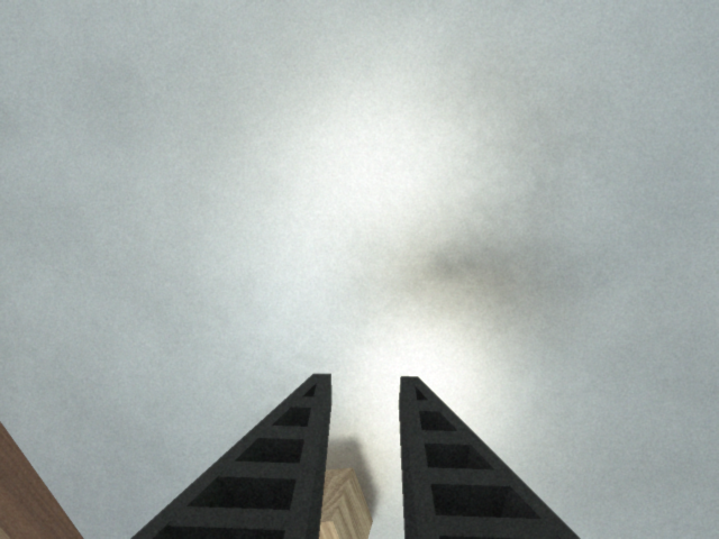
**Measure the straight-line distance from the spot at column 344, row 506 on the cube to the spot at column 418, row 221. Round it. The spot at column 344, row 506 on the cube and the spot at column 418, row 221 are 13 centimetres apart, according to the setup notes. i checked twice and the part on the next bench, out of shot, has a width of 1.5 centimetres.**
13 centimetres

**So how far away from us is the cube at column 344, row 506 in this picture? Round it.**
approximately 19 centimetres

